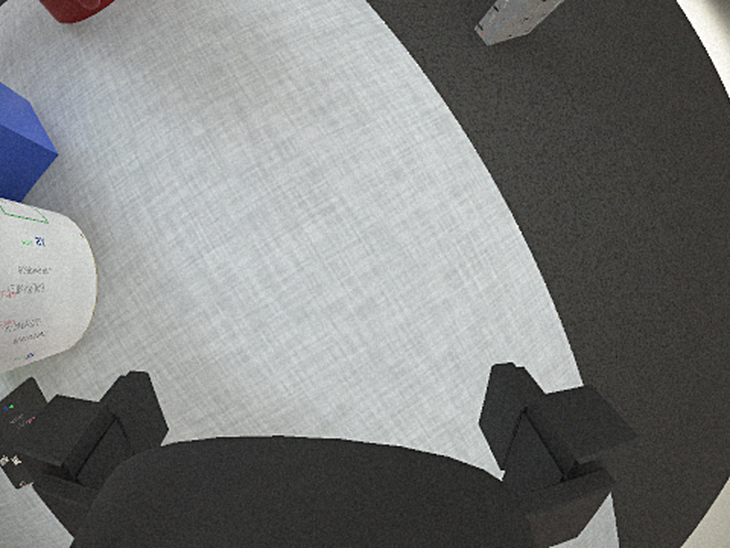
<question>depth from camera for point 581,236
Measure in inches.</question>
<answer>~51.8 inches</answer>
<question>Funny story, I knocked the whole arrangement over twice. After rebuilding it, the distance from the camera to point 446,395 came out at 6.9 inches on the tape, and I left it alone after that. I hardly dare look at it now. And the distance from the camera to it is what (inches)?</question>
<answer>6.9 inches</answer>
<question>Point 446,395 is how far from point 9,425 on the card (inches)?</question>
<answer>~10.5 inches</answer>
